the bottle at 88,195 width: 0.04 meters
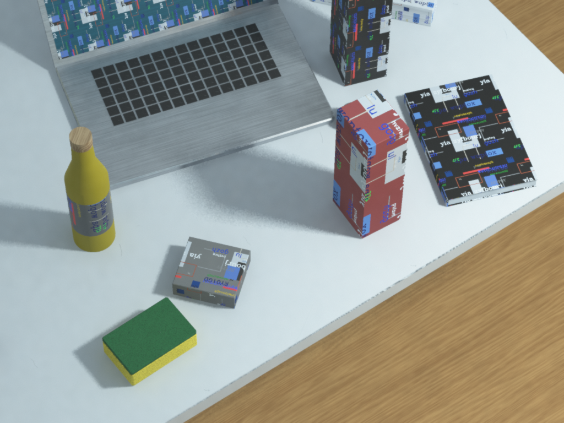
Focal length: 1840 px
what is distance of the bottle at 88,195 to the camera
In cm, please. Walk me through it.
Actual size ~ 4.0 cm (from the question)
Endpoints: (66, 192), (109, 186)
Size in pixels = sqrt((109 - 66)**2 + (192 - 186)**2) = 43 px
Distance = focal length * actual size / size in pixels = 1840 * 4.0 / 43 = 171.2 cm
